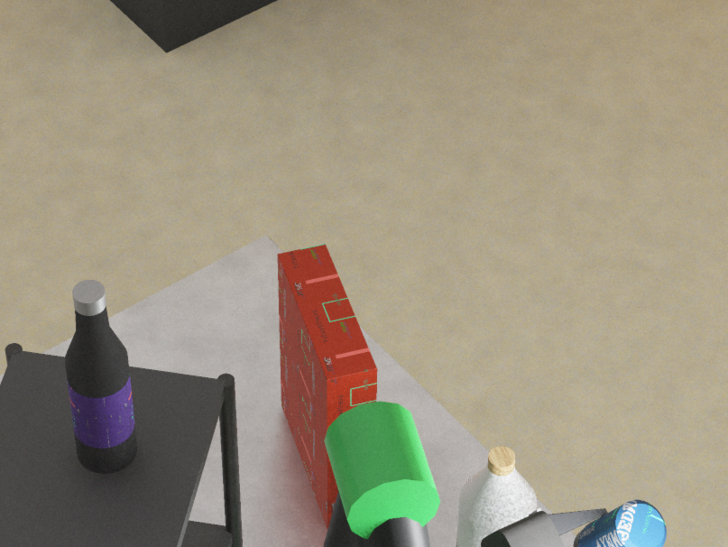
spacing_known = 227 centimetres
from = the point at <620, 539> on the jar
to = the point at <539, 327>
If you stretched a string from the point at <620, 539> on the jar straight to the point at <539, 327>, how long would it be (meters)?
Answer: 2.27 m
